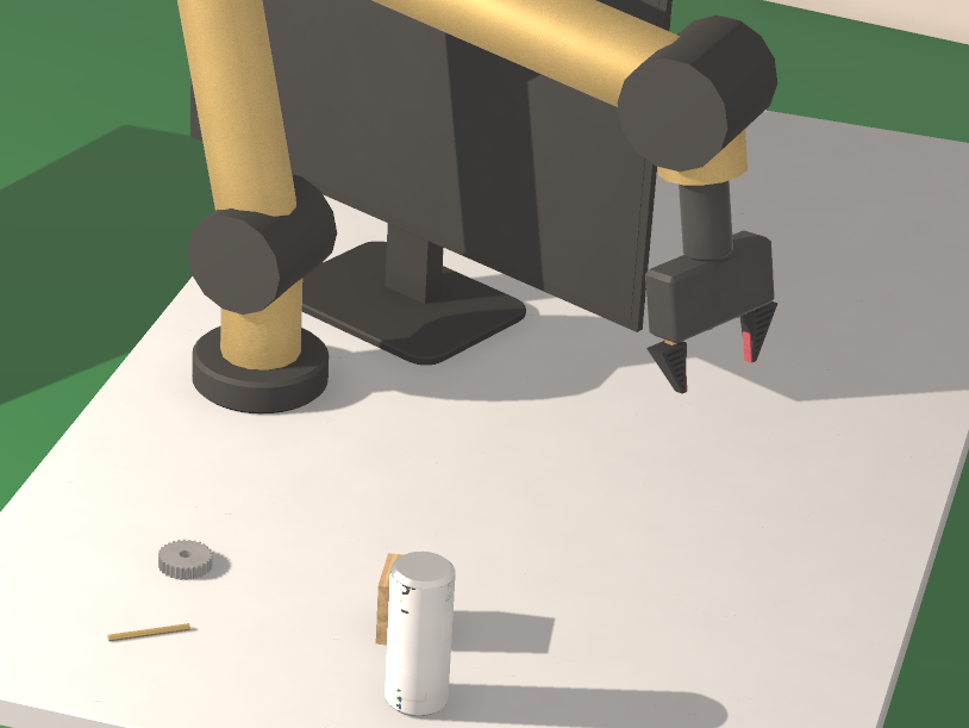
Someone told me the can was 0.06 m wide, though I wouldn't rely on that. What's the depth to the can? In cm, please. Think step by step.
Actual size ≈ 5.2 cm
Opposite edges: (388, 632), (451, 635)
Size in the image = √((451 - 388)² + (635 - 632)²) = 63 px
Focal length ≈ 3100 px
Distance from the camera = focal length × actual size / size in the image = 3100 × 5.2 / 63 = 255.9 cm
